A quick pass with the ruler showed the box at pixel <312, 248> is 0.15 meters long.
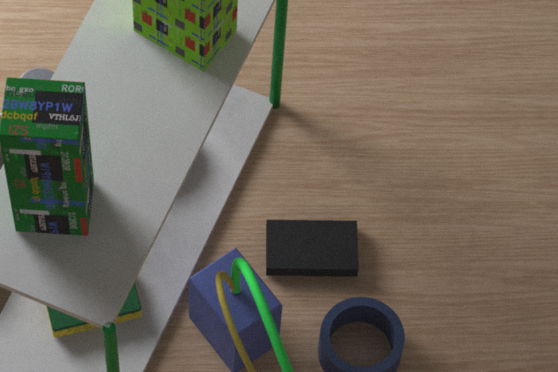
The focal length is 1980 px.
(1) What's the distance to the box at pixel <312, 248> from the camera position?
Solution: 3.26 meters
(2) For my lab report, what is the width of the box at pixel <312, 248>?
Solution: 0.1 meters
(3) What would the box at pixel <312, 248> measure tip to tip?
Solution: 0.15 meters
